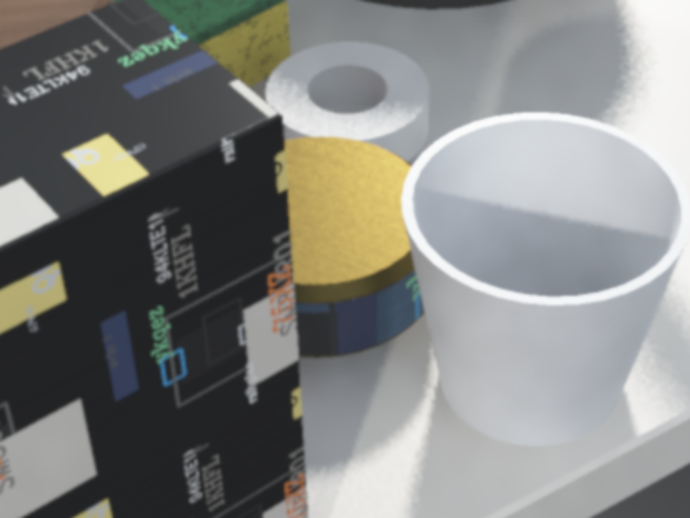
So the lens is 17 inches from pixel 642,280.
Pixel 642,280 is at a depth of 17 inches.
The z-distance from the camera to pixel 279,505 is 16.8 inches.
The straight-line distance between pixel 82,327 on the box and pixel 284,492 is 4.3 inches.
